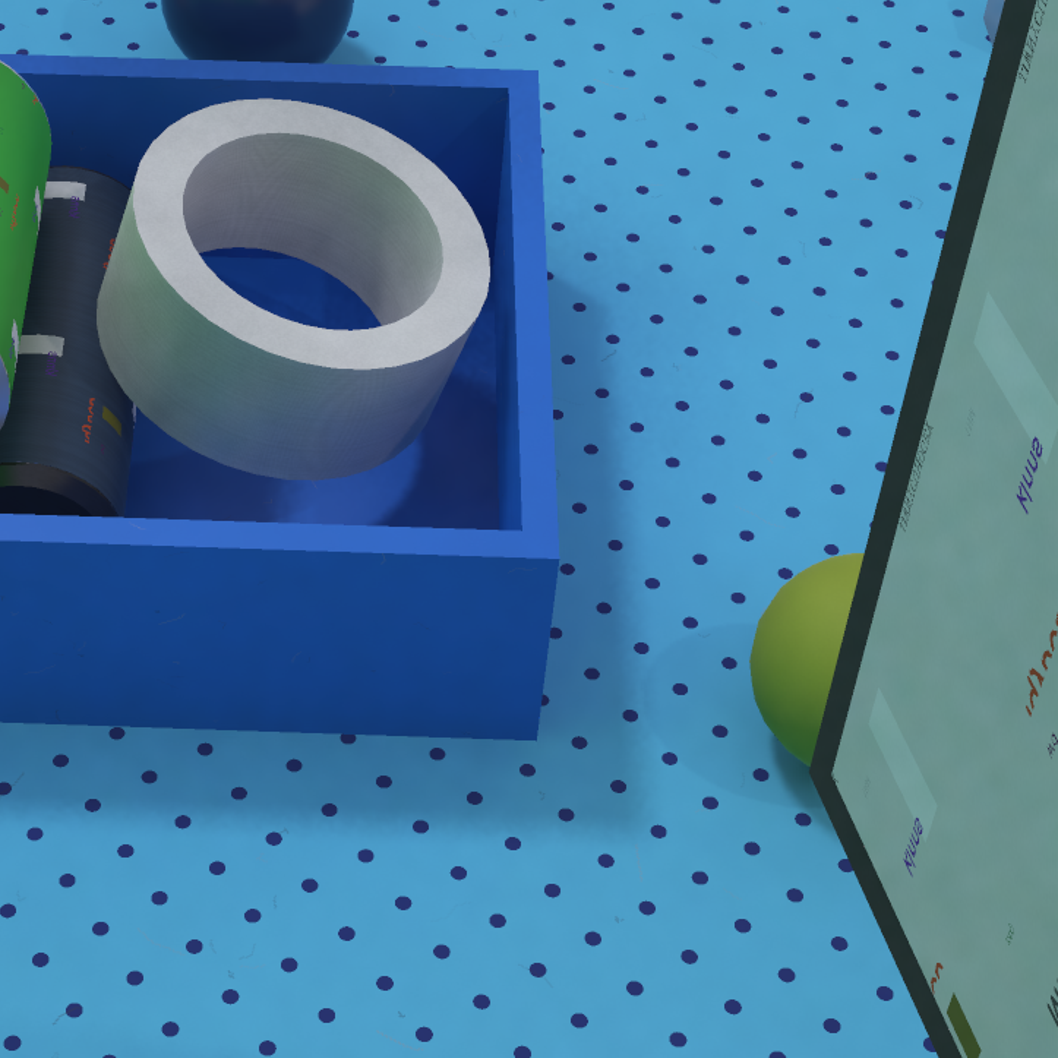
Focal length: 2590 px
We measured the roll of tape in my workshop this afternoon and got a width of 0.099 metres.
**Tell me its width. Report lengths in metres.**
0.099 metres

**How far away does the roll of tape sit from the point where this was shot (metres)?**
~0.69 metres

